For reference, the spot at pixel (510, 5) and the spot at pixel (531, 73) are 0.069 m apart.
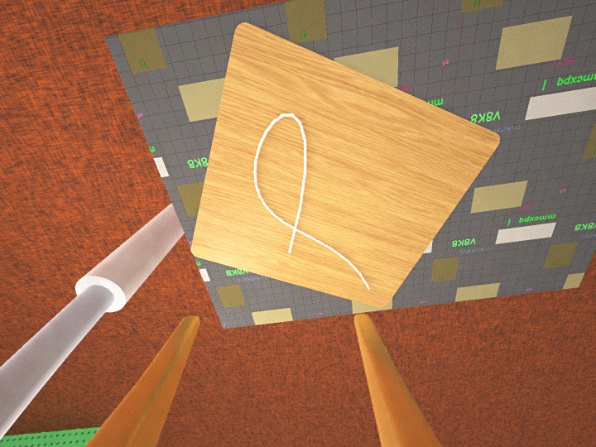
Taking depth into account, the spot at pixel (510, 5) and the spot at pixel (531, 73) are 0.069 m apart.
